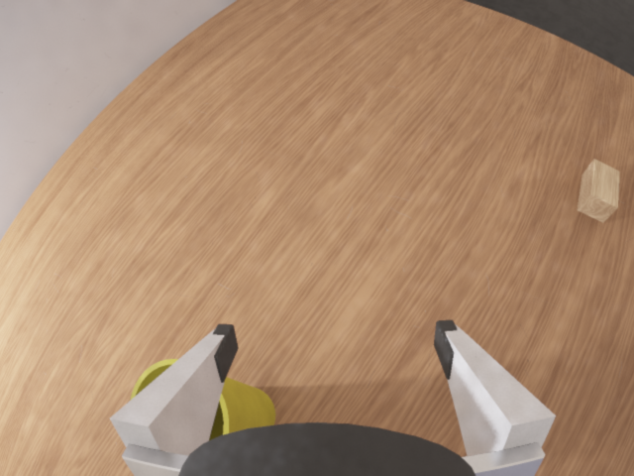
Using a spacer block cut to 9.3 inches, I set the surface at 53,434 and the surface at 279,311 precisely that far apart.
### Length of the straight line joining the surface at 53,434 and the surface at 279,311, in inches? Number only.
9.3

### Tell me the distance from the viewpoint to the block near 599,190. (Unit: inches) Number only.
7.5

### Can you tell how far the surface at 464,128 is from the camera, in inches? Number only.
10.3

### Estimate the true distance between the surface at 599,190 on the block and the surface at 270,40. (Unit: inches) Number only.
14.4

